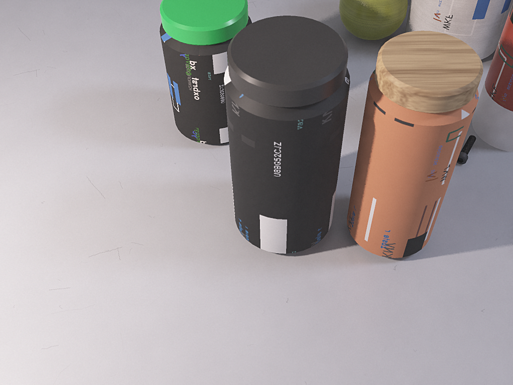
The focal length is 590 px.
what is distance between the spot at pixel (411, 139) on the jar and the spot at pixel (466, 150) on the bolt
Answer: 17 cm
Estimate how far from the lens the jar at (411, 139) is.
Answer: 31.9 cm
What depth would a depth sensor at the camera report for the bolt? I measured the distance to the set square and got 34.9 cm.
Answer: 46.7 cm
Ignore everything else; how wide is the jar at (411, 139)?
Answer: 5.8 cm
